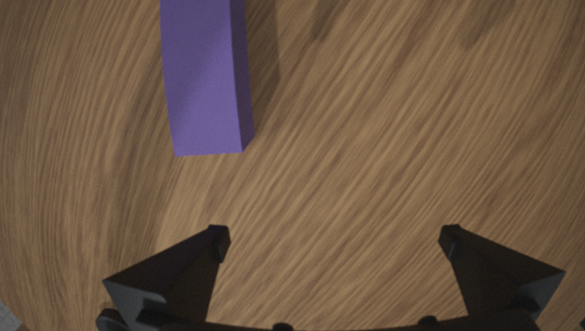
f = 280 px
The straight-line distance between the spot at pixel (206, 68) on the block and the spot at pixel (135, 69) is 8.8 cm.
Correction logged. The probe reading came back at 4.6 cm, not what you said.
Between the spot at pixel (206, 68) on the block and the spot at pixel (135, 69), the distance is 4.6 cm.
